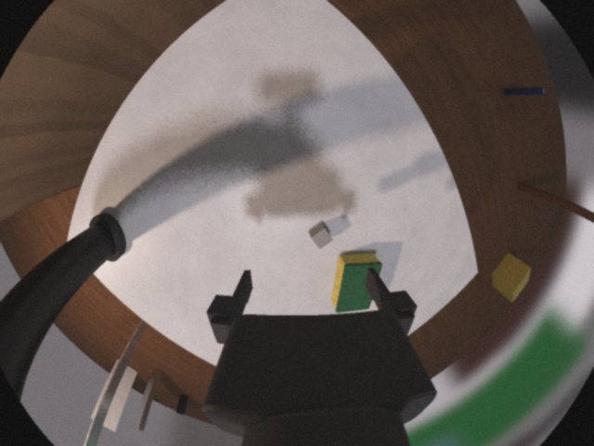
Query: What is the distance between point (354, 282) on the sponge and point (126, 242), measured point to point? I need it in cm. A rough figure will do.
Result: 39 cm
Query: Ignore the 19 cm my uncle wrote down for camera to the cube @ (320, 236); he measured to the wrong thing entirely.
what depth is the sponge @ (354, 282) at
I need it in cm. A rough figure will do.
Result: 29 cm
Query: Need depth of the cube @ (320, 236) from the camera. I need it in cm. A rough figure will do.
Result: 28 cm
